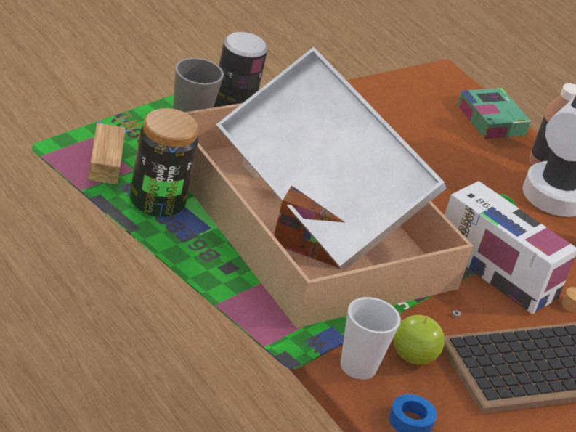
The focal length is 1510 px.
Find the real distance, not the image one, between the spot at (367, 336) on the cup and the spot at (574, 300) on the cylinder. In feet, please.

approximately 1.2 feet

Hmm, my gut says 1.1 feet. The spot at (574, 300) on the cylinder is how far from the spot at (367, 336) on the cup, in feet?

approximately 1.2 feet

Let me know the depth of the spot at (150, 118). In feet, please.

approximately 6.6 feet

